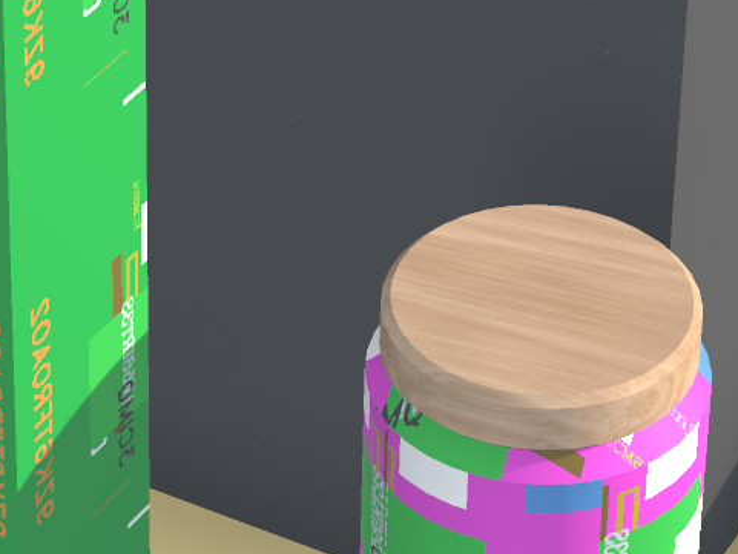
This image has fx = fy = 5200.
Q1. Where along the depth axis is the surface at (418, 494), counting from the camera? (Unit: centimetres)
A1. 109 cm

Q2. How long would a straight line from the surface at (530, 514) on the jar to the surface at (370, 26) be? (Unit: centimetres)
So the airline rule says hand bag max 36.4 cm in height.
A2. 13.3 cm

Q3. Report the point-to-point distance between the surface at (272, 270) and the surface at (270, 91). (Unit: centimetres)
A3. 5.2 cm

